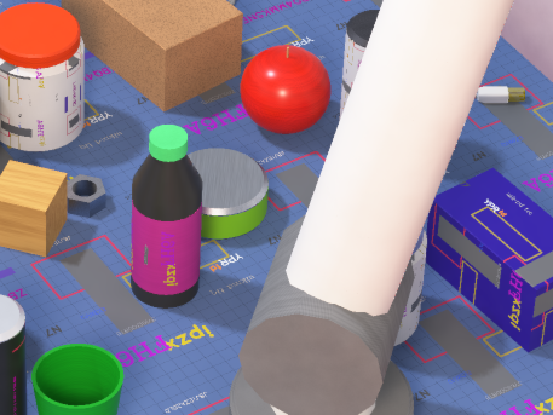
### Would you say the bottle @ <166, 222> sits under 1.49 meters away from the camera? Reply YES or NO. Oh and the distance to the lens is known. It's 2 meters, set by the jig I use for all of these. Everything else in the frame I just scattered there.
NO.

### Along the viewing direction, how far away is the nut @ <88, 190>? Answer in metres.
Approximately 2.14 meters.

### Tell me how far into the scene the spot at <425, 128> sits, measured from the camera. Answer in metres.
Approximately 1.73 meters.

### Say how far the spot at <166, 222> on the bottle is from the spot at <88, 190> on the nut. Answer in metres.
Approximately 0.16 meters.

